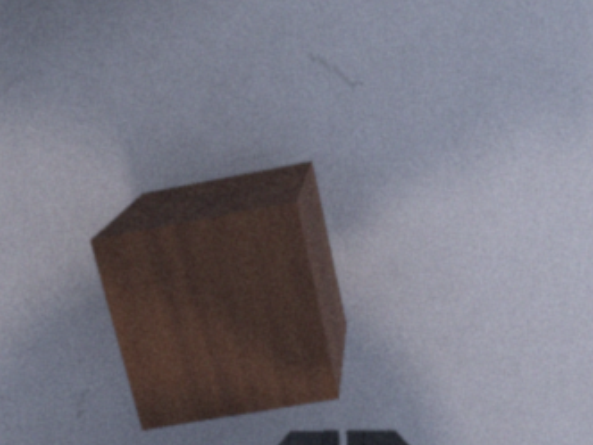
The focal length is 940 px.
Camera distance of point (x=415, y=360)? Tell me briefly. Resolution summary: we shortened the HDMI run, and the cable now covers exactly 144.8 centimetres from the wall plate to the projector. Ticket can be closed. Depth: 15.7 centimetres.
